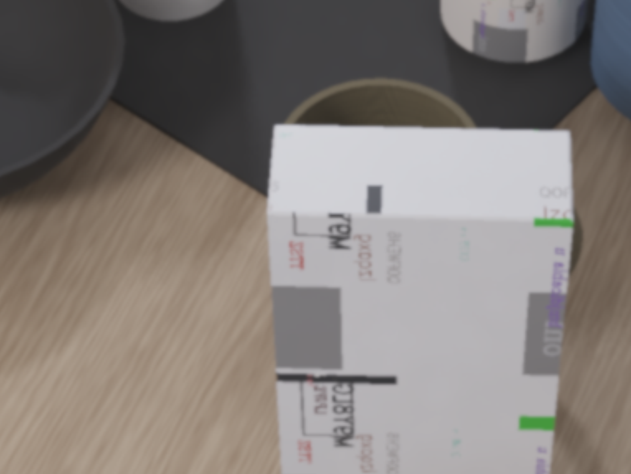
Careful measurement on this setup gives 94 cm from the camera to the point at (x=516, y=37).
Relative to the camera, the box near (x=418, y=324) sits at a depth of 72 cm.
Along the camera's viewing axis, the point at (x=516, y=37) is 94 cm out.
